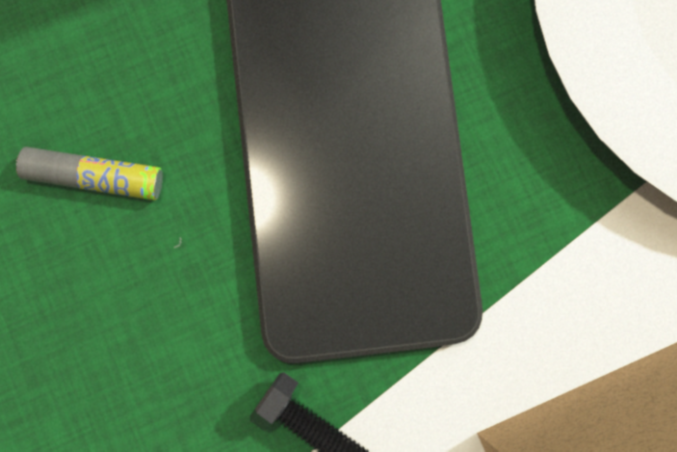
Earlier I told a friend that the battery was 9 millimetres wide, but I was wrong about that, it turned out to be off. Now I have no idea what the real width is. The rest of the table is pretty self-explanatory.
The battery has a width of 10 millimetres.
